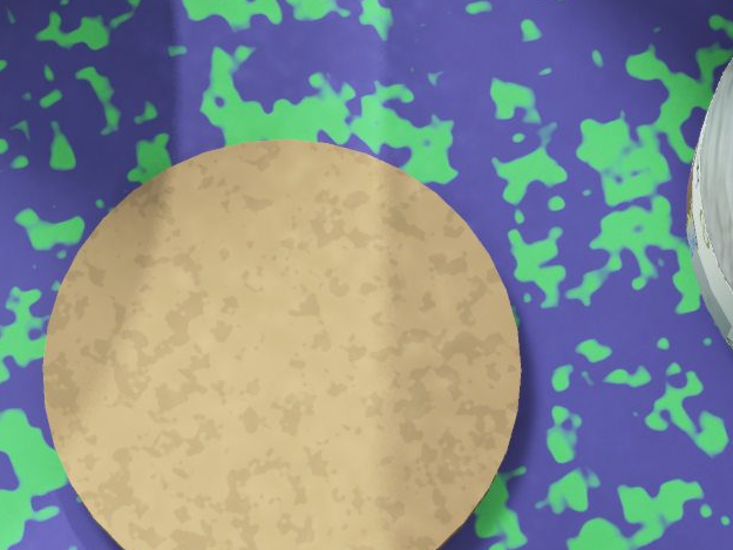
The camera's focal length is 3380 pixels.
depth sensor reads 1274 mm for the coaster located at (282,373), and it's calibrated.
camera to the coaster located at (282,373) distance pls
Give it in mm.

1274 mm

